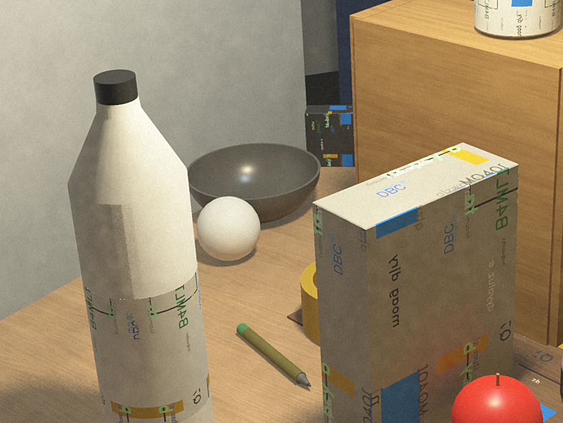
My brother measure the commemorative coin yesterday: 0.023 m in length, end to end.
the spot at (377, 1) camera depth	2.659 m
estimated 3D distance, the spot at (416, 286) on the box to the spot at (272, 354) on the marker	0.215 m
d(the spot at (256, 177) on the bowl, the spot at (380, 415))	0.524 m
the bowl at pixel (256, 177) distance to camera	1.366 m
